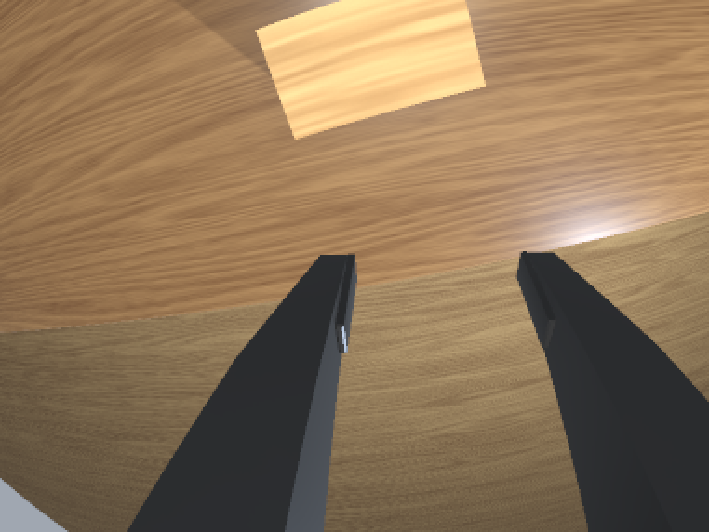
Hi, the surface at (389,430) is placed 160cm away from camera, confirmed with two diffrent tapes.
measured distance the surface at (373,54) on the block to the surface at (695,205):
25.4cm
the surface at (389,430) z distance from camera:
160cm
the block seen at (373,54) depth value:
15.6cm
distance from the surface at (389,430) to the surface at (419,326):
57.1cm
